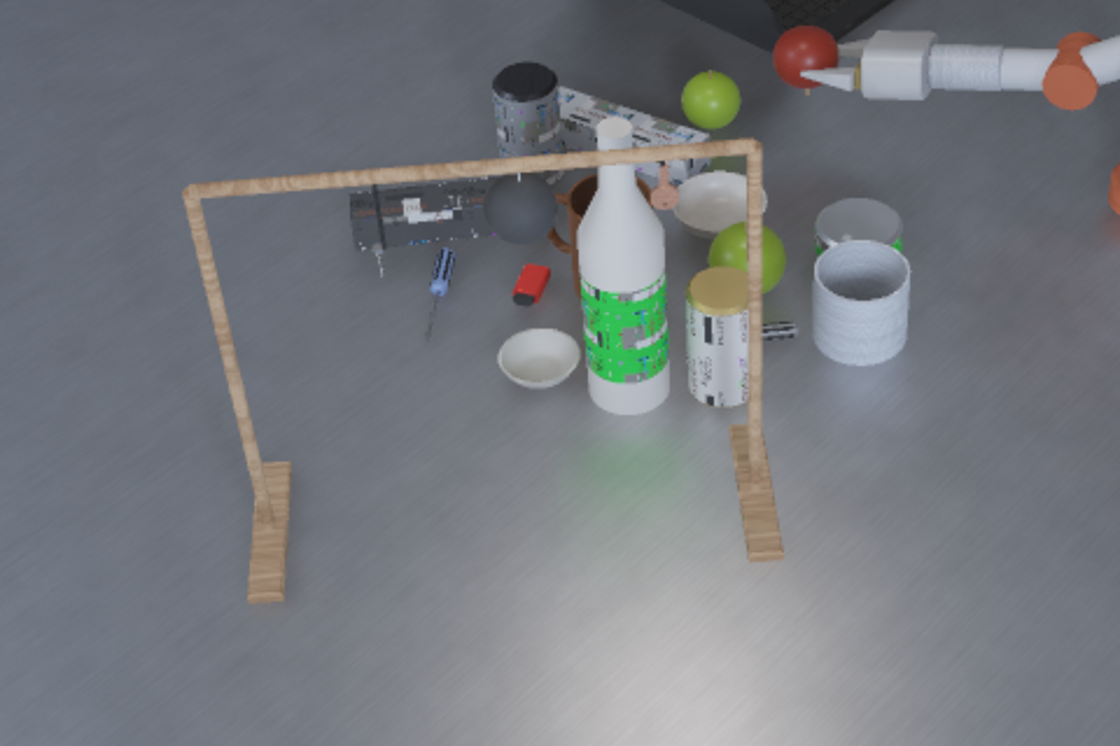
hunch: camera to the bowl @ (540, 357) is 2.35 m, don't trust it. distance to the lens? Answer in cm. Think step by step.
Physical size ≈ 7.3 cm
Edge pixels: (500, 359), (577, 359)
Size in pixels = 577 - 500 = 77 px
Focal length ≈ 2120 px
Distance = focal length × physical size / size in pixels = 2120 × 7.3 / 77 = 201.0 cm
